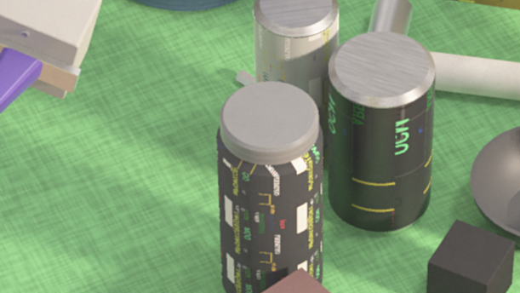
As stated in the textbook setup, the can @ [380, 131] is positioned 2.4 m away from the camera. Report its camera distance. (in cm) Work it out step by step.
Depth = 240.0 cm (from the question)
Answer: 240.0 cm
